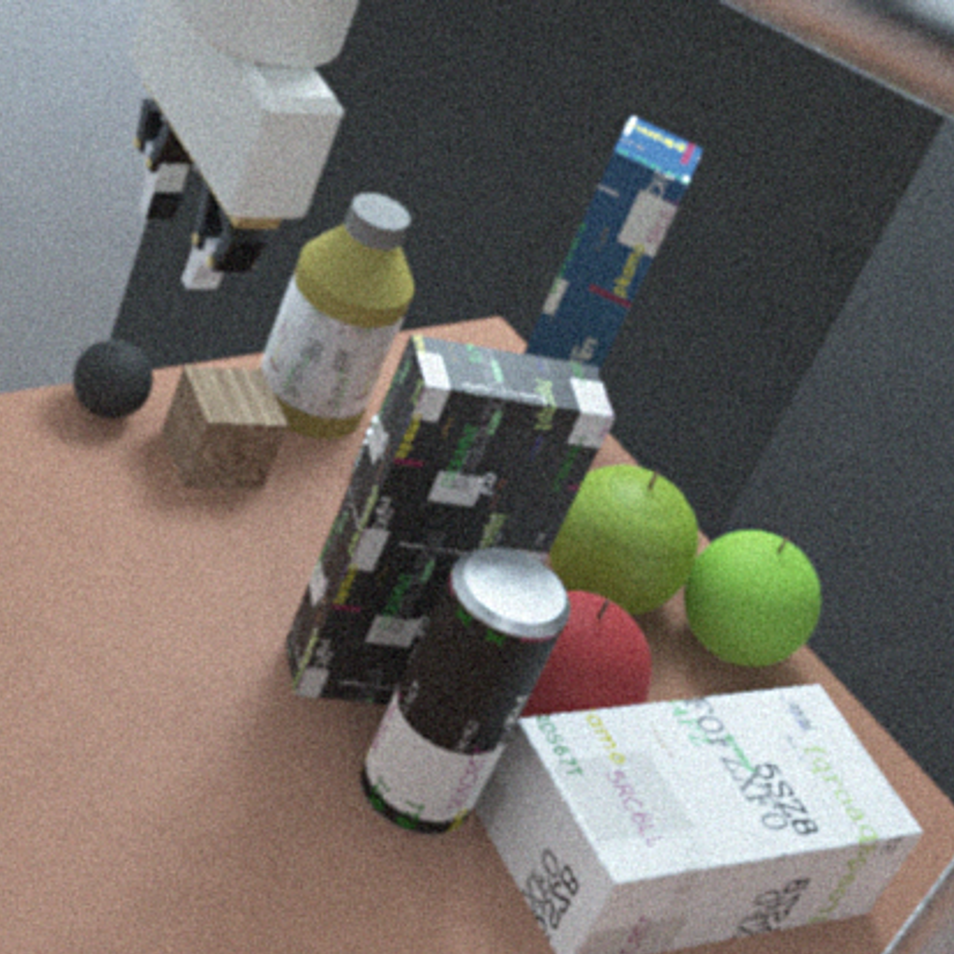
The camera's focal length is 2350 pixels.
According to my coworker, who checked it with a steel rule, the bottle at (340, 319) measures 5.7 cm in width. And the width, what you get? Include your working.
Actual size ≈ 5.7 cm, as given
No estimate is needed, so the answer is 5.7 cm.
